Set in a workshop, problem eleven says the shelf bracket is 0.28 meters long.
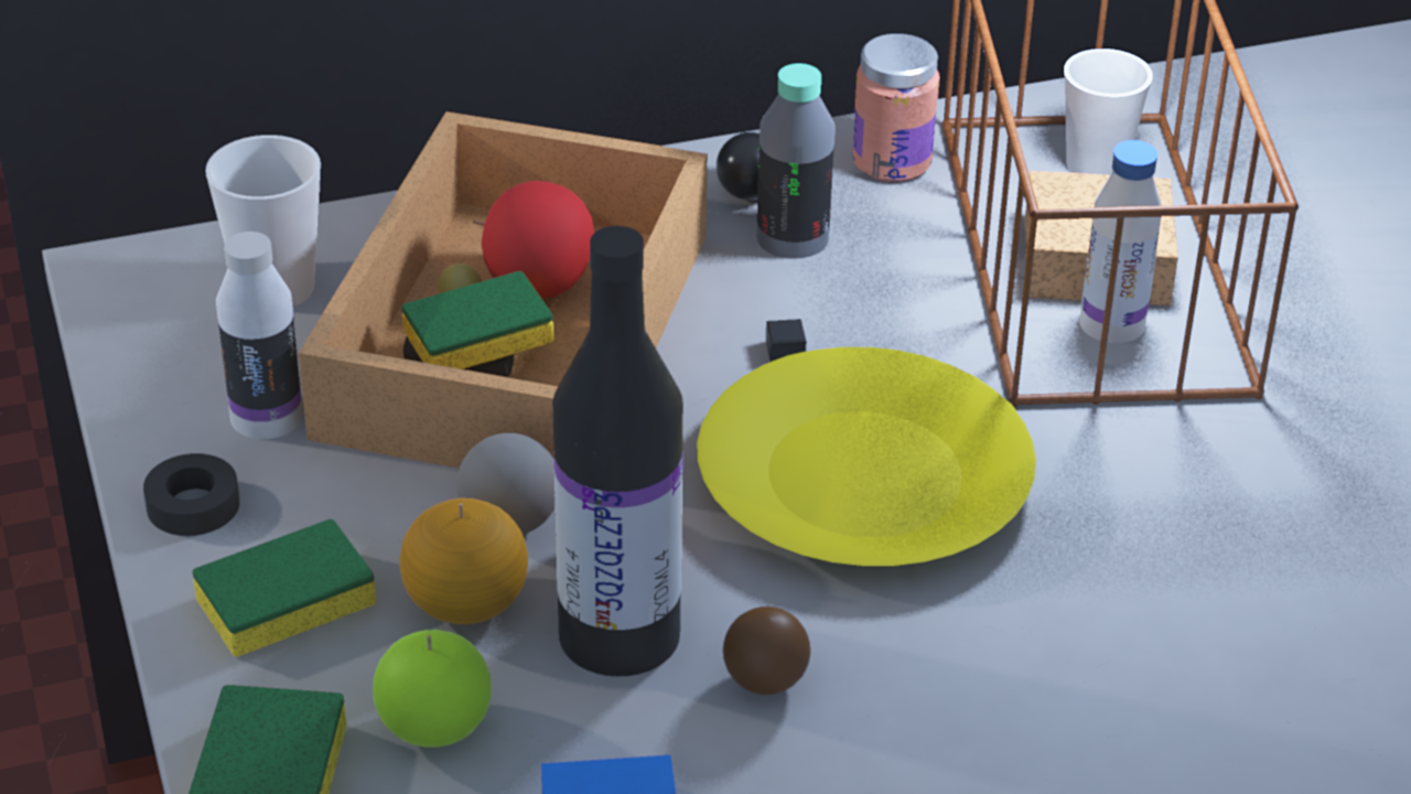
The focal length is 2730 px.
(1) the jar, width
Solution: 0.06 meters
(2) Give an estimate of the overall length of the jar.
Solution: 0.11 meters
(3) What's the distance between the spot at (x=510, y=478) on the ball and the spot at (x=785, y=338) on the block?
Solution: 0.27 meters
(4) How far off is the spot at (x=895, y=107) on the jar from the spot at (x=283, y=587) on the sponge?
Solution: 0.63 meters
